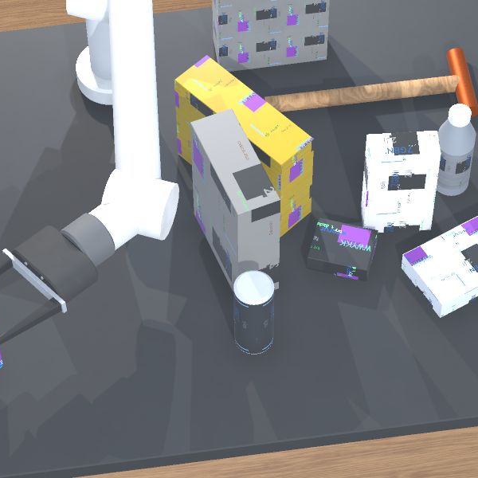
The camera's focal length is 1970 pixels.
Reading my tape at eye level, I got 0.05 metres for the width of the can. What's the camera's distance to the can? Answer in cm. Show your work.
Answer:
True span ≈ 5.0 cm, as given
Edges: (234, 312), (273, 312)
Apparent span = 273 - 234 = 39 px
Depth = focal length × true span / apparent span = 1970 × 5.0 / 39 = 252.6 cm
